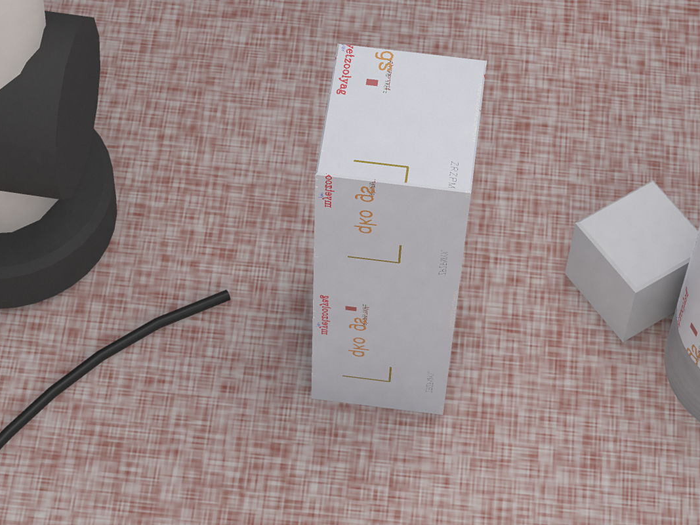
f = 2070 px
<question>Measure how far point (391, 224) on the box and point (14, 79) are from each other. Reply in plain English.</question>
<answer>A string stretched from point (391, 224) on the box to point (14, 79) would measure 0.191 m.</answer>
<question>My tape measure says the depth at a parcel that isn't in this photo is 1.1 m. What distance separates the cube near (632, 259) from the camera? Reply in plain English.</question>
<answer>The cube near (632, 259) is at a depth of 0.999 m.</answer>
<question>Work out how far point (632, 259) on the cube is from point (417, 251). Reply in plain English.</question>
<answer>Taking depth into account, point (632, 259) on the cube and point (417, 251) are 0.154 m apart.</answer>
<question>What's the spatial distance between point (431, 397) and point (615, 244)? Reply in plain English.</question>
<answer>The distance from point (431, 397) to point (615, 244) is 0.117 m.</answer>
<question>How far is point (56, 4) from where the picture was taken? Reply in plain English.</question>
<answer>Seen from the camera, point (56, 4) lies at a depth of 1.141 m.</answer>
